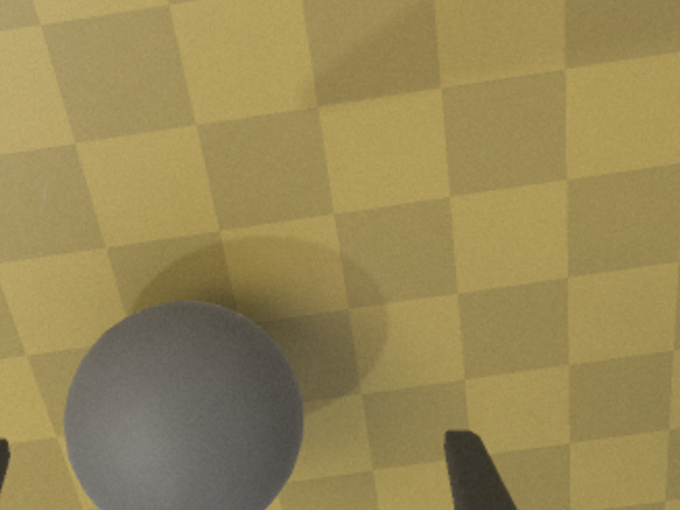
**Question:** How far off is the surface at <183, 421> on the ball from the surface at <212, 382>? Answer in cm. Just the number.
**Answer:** 1

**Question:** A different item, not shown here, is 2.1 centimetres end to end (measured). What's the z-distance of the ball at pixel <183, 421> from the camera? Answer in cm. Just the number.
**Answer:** 21.2

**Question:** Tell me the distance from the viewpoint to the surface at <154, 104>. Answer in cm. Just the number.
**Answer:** 22.8

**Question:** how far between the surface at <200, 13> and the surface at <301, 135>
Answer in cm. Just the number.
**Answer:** 3.7

